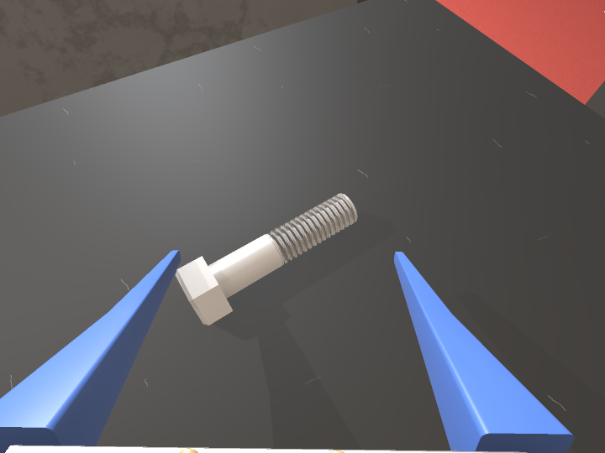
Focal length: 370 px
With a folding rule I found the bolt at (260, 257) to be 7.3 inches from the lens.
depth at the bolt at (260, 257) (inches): 7.3
